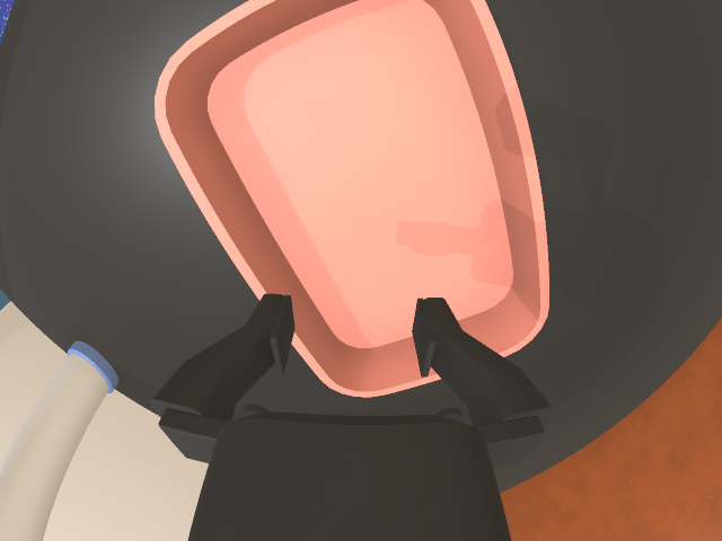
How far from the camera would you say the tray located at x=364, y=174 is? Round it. 7 in
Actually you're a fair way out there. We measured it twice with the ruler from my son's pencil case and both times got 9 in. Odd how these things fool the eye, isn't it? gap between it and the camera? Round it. 9 in
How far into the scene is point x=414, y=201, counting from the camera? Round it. 9 in
